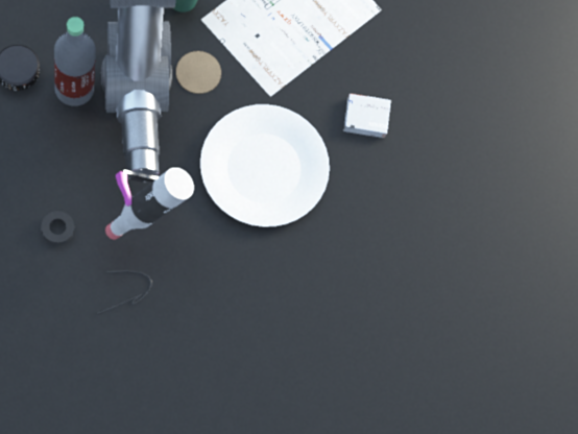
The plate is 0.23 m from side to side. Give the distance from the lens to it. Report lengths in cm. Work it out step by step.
Physical size ≈ 23.0 cm (given)
Edges: (220, 120), (309, 210)
Size in pixels = √((309 - 220)² + (210 - 120)²) = 127 px
Focal length ≈ 1840 px
Depth = focal length × physical size / size in pixels = 1840 × 23.0 / 127 = 333.2 cm
